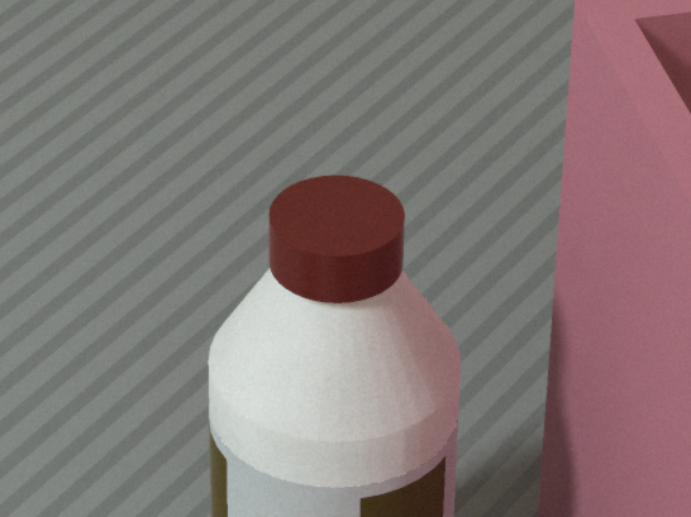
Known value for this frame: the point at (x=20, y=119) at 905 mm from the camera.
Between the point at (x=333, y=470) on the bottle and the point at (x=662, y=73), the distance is 113 mm.
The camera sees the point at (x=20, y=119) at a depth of 905 mm.
